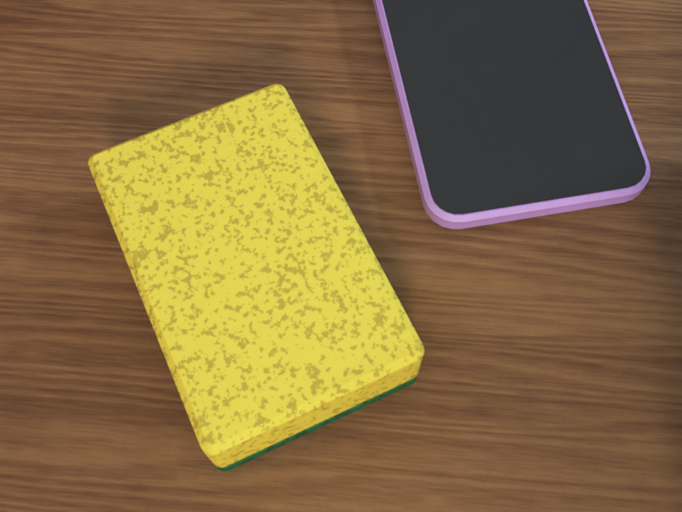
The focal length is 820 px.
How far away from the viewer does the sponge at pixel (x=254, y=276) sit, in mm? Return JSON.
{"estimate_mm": 230}

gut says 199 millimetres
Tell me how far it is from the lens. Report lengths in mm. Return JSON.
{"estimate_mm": 230}

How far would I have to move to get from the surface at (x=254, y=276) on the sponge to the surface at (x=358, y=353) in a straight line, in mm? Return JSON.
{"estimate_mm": 37}

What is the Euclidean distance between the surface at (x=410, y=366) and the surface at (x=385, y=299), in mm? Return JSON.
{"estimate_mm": 20}

